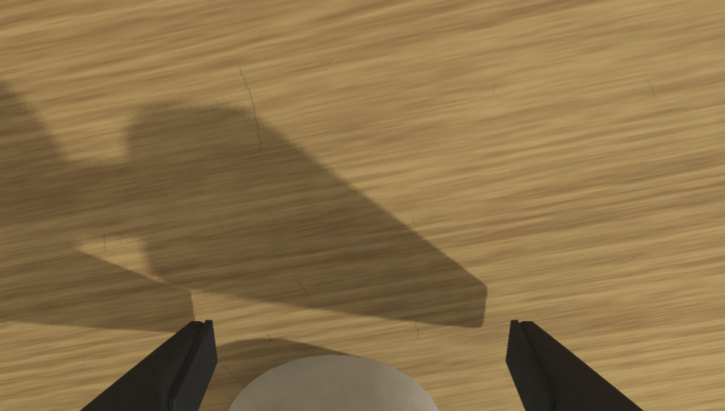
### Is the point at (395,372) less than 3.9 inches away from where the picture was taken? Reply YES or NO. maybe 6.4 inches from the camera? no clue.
NO.

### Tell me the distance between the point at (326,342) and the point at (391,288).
0.8 inches.

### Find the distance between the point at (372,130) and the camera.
4 inches.

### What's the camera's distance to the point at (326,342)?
4.8 inches.

